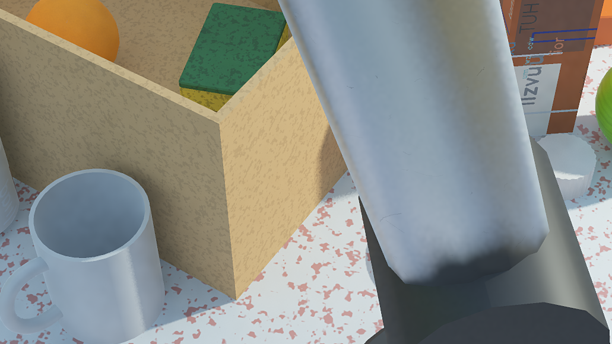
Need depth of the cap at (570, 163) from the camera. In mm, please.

812 mm.

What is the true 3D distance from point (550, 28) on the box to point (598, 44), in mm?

161 mm.

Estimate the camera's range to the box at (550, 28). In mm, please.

780 mm.

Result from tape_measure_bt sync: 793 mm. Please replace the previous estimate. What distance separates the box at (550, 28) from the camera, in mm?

793 mm.

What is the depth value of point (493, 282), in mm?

518 mm.

